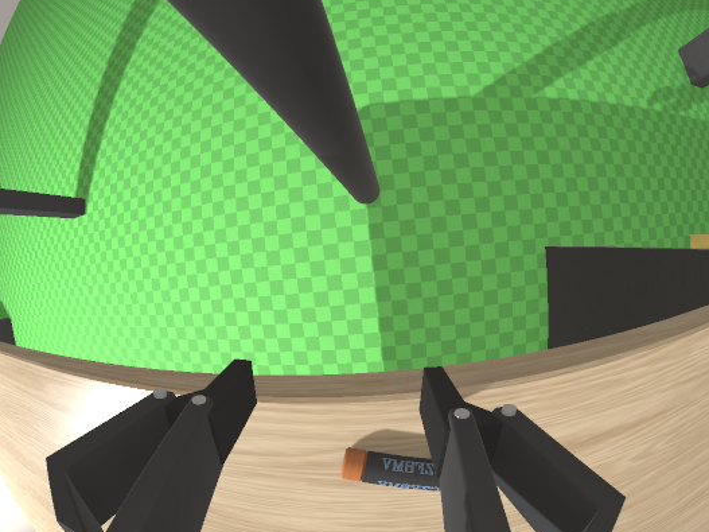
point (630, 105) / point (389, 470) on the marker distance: 1.498 metres.
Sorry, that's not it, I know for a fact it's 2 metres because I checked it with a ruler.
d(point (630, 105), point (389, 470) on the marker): 2 metres.
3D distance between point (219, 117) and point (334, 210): 0.786 metres.
